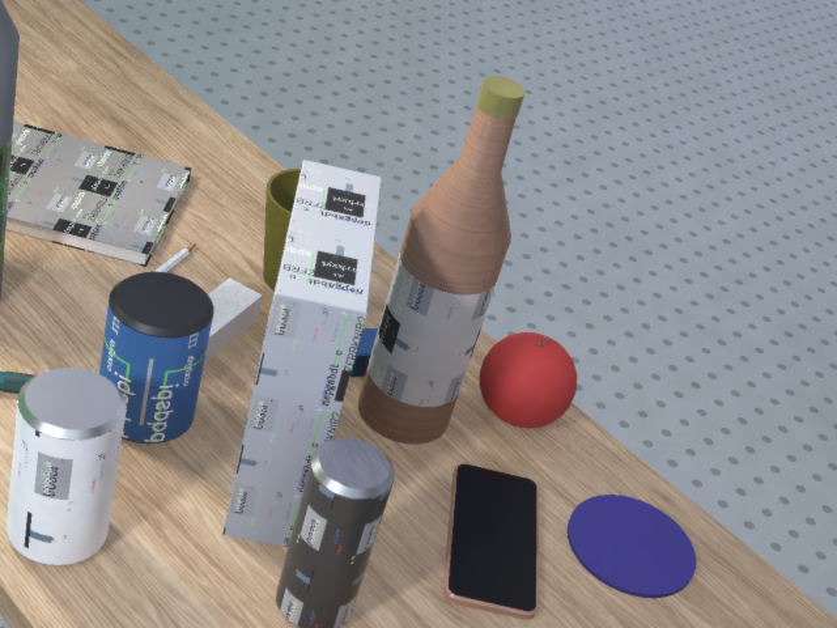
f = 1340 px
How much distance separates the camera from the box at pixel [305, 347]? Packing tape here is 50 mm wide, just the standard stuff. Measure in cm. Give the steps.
Physical size ≈ 5.7 cm
Edges: (262, 346), (351, 366)
Apparent size = sqrt((351 - 262)^2 + (366 - 346)^2) = 91 px
Distance from the camera = focal length * physical size / apparent size = 1340 * 5.7 / 91 = 83.9 cm
